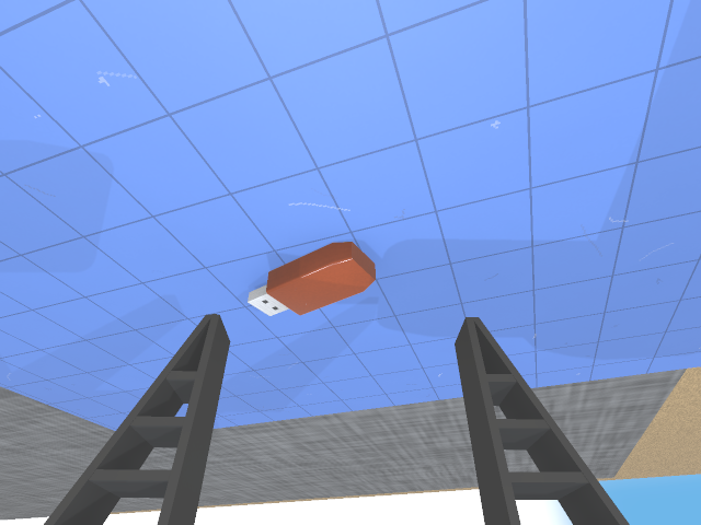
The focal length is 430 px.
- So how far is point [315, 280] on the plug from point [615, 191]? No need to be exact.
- Just about 9 cm.
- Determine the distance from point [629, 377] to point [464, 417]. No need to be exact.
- Straight line: 10 cm.
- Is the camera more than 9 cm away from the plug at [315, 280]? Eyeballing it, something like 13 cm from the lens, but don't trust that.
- yes
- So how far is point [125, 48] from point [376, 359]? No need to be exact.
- The distance is about 16 cm.
